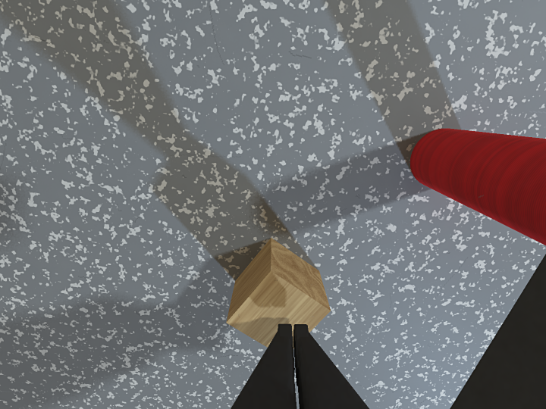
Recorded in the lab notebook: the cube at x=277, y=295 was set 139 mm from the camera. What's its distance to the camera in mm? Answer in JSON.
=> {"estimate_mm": 139}
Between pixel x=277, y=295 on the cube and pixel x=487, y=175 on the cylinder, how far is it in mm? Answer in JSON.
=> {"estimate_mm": 98}
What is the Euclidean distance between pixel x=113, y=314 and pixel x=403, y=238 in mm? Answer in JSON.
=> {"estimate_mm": 187}
